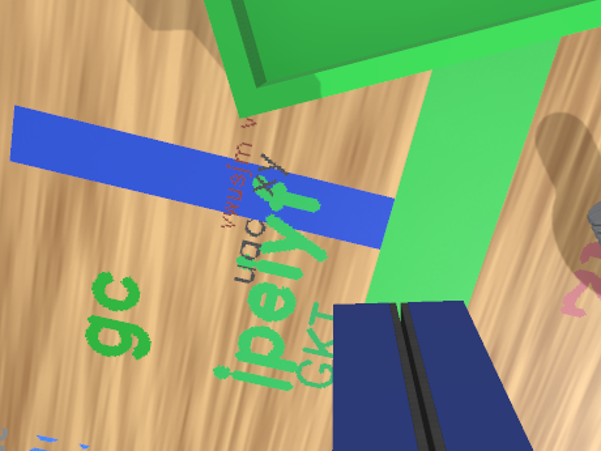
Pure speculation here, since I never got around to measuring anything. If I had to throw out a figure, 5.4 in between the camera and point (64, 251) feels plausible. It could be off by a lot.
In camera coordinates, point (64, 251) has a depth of 6.5 in.
